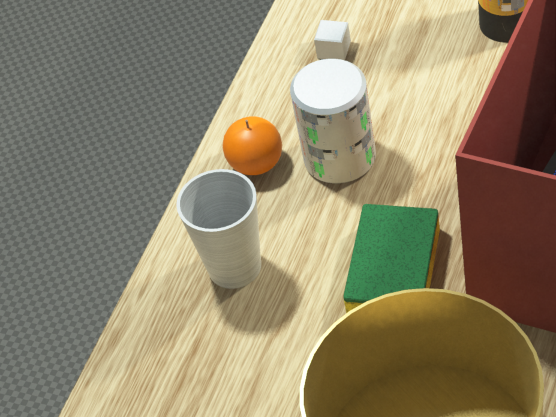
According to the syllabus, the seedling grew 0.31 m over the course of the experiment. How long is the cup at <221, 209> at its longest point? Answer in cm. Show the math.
Distance from the camera: about 144.7 cm
Edge pixels: (202, 172), (255, 278)
Span in the image = sqrt((255 - 202)^2 + (278 - 172)^2) = 119 px
Focal length: about 1530 px
Physical span = distance from the camera * span in the image / focal length = 144.7 * 119 / 1530 = 11.3 cm
